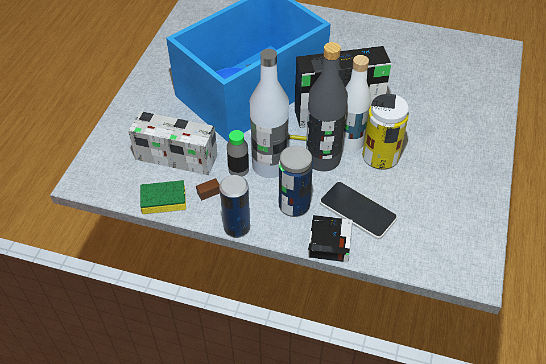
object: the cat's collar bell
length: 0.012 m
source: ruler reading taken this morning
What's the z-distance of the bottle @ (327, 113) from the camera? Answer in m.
roughly 1.241 m
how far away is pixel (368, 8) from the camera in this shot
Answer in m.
roughly 3.001 m
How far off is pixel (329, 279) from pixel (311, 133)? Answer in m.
roughly 0.881 m
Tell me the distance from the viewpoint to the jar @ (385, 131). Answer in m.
roughly 1.284 m
